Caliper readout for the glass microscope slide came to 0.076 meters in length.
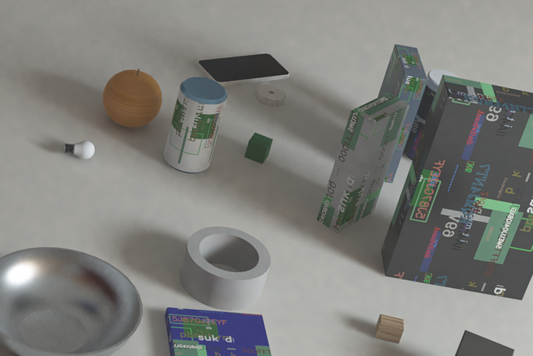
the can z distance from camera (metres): 1.9
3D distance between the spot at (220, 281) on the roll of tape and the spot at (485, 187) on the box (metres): 0.4
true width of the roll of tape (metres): 0.1
